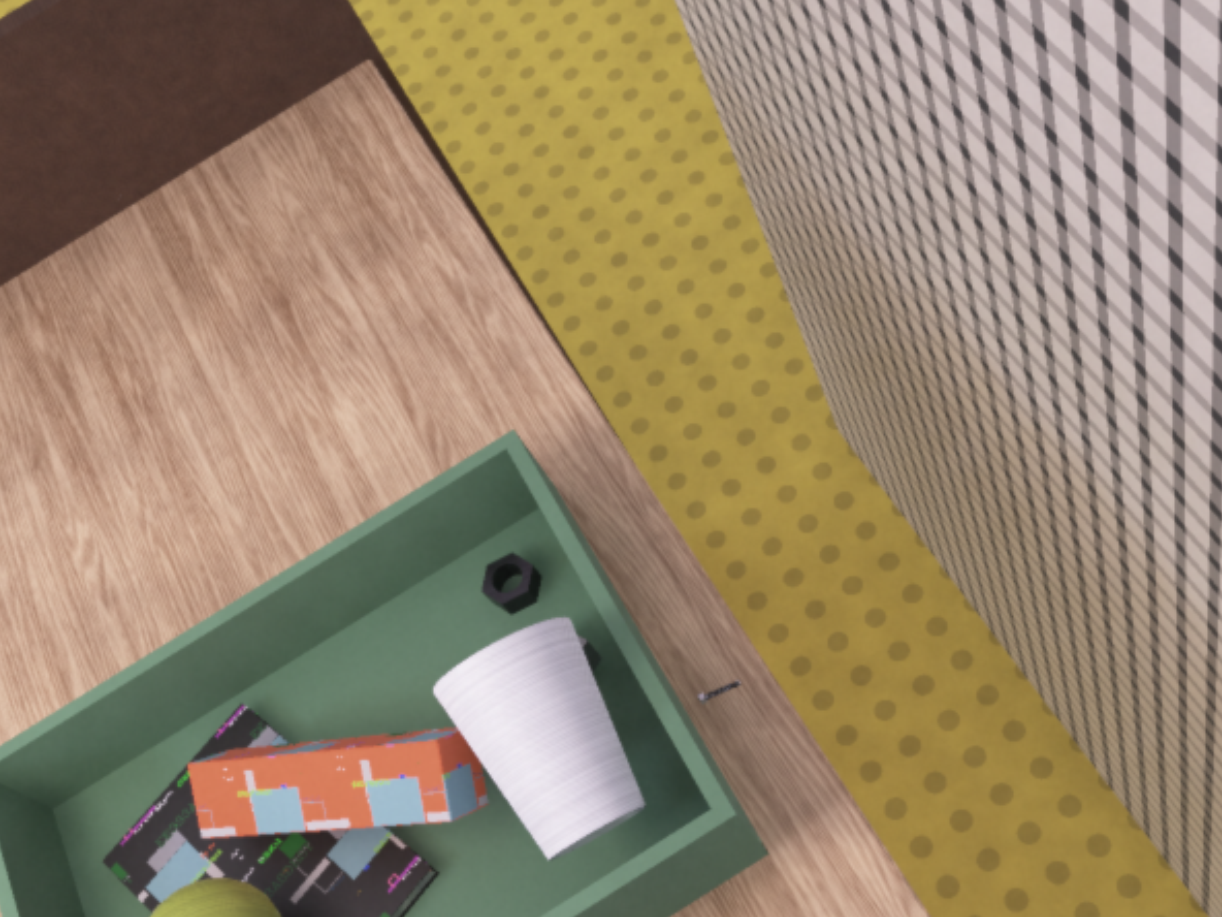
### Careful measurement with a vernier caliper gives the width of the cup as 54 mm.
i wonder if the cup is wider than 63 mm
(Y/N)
N

